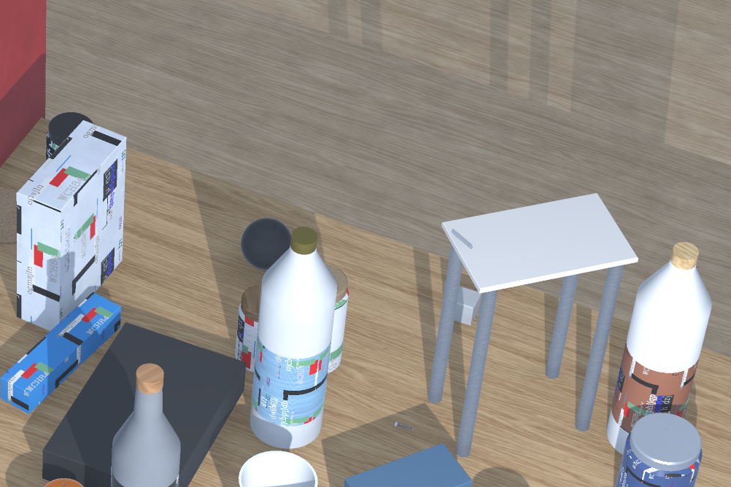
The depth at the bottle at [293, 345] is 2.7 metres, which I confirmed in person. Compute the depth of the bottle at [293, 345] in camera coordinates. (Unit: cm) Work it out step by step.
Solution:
Depth = 270.0 cm (from the question)
So the depth is 270.0 cm.
